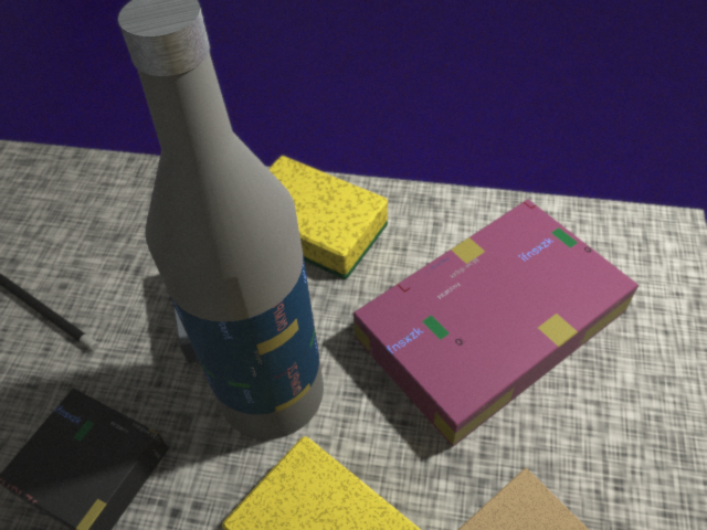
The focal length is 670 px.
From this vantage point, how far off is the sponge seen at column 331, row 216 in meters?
0.541

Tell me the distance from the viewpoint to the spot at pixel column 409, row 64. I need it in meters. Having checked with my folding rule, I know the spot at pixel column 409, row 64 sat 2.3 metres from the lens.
2.3

